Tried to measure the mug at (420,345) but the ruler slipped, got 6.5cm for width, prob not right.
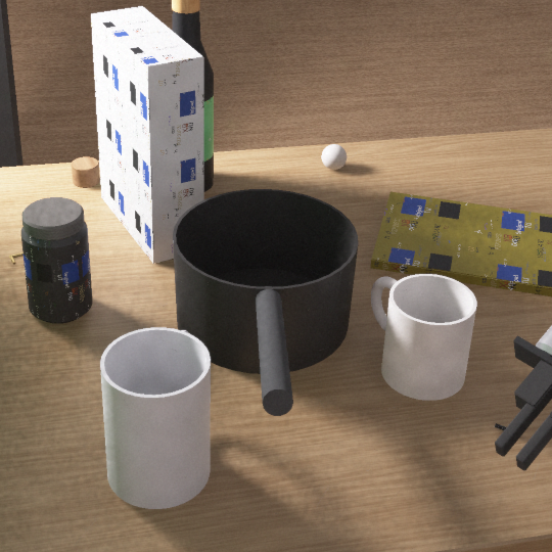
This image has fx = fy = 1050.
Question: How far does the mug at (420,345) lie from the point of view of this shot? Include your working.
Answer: Physical span ≈ 7.4 cm
Edges: (384, 337), (470, 337)
Span in the image = 470 − 384 = 86 px
Depth = focal length × physical span ÷ span in the image = 1050 × 7.4 ÷ 86 = 90.3 cm
